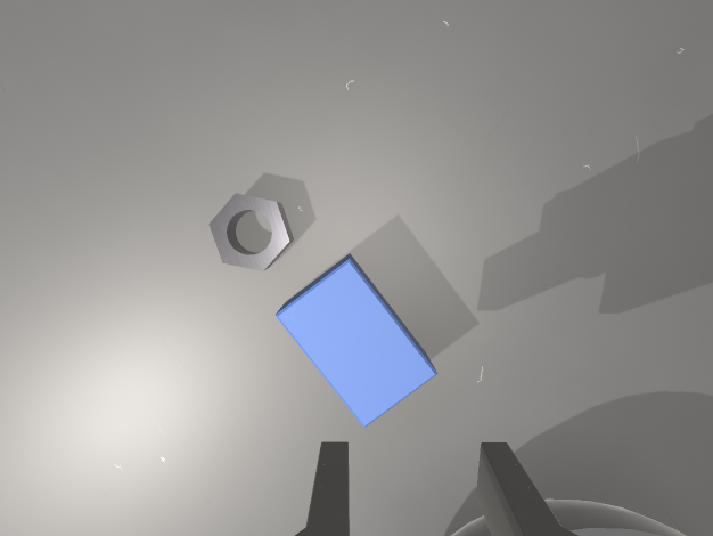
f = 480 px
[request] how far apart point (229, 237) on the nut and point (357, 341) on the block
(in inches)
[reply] 3in
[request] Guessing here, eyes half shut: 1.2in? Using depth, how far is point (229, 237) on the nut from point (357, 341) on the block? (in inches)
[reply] 3in
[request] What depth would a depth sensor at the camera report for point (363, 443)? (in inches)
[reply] 9.7in
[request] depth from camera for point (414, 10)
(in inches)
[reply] 8.9in
